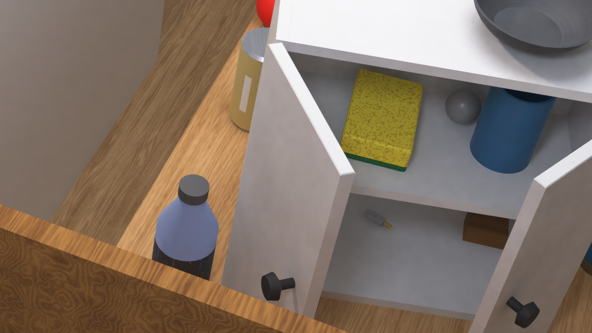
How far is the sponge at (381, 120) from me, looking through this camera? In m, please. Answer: 1.35m
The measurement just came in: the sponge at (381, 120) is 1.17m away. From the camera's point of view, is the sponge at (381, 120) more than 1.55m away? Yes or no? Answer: no
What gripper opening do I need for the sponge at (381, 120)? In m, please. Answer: 0.06m
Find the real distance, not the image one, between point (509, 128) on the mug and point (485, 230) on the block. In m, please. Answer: 0.19m
